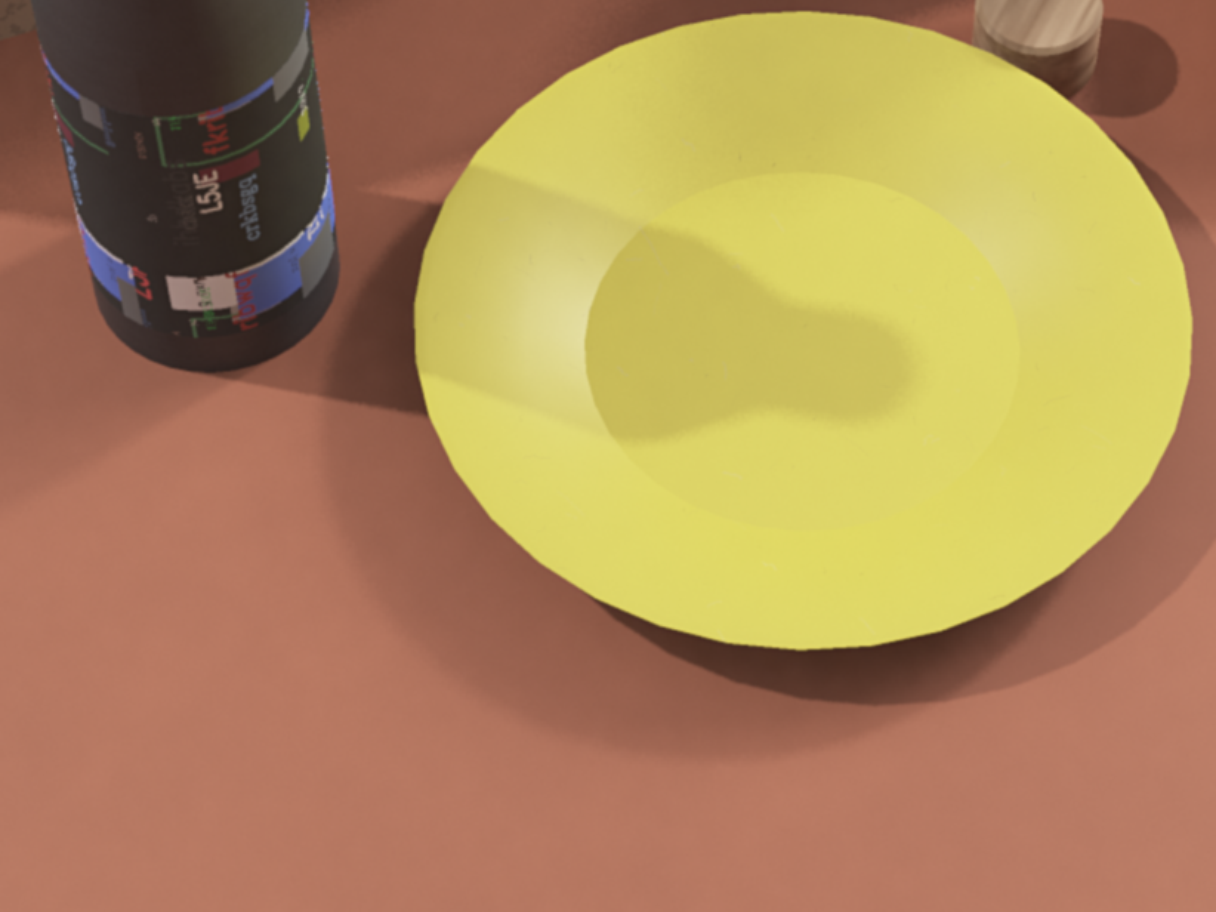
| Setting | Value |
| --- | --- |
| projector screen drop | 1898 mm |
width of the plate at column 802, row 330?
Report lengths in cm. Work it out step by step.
Distance ≈ 93.8 cm
Opposite edges: (416, 330), (1190, 330)
Size in the image = 1190 - 416 = 774 px
Focal length ≈ 3950 px
Physical size = distance * size in the image / focal length = 93.8 * 774 / 3950 = 18.4 cm
